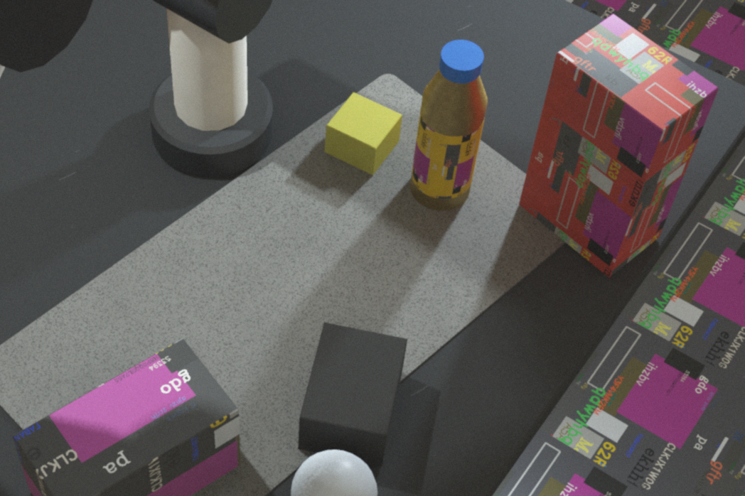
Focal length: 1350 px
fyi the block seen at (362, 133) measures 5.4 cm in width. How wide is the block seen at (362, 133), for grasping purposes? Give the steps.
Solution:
Real size ≈ 5.4 cm, as given
So the width is 5.4 cm.
